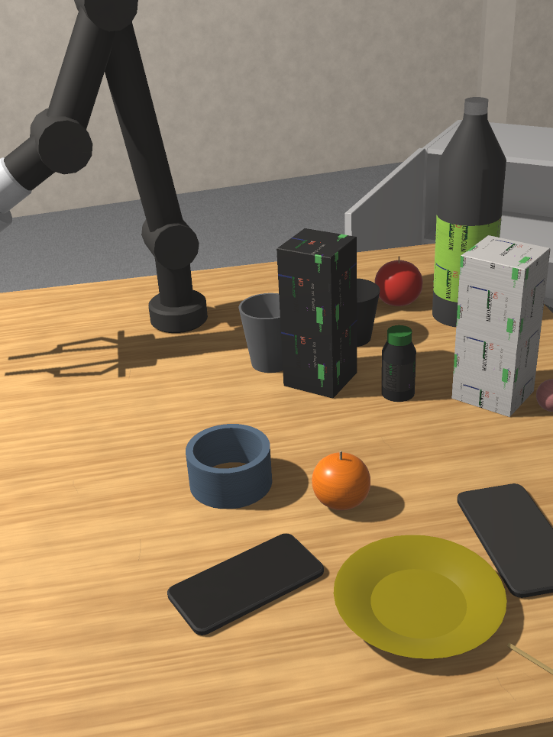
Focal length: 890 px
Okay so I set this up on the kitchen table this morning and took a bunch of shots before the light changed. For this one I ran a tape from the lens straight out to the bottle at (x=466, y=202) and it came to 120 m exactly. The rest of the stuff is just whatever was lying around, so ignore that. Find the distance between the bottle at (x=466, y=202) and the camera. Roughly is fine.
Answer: I think there's been a mix-up: it looks like 119 cm, not 120 m.
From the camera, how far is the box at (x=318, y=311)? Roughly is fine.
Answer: 108 cm
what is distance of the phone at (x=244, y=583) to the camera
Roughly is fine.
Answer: 84 cm
